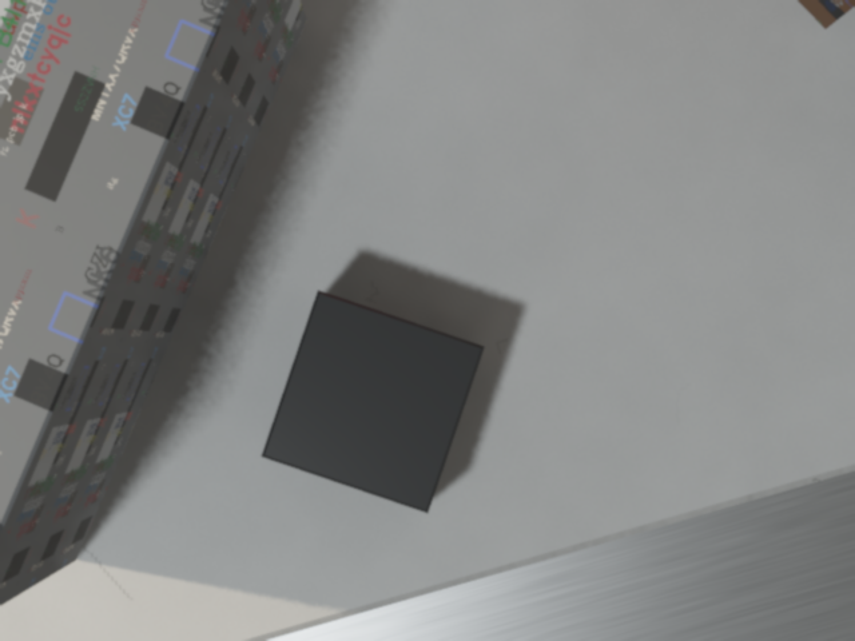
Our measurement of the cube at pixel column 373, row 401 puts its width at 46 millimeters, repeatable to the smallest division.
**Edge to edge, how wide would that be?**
46 millimeters

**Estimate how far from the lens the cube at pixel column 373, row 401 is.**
746 millimeters

